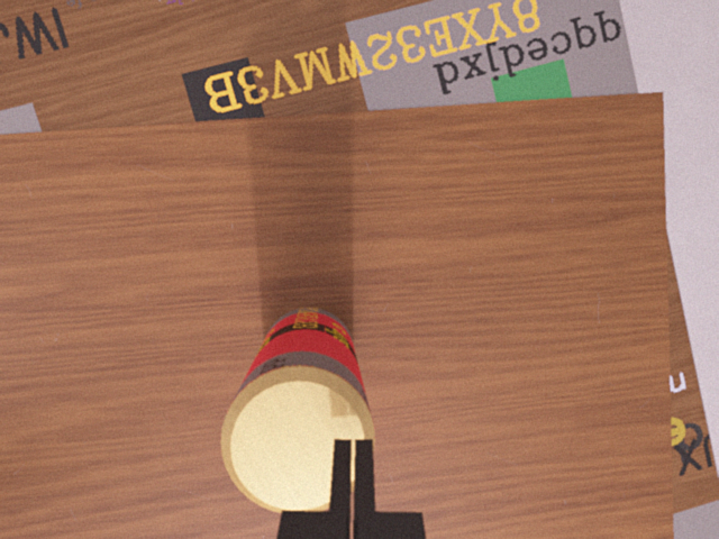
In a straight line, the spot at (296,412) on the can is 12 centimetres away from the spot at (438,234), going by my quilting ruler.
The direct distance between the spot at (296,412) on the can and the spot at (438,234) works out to 12 centimetres.
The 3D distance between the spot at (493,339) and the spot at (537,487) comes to 7 centimetres.
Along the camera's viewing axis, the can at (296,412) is 12 centimetres out.
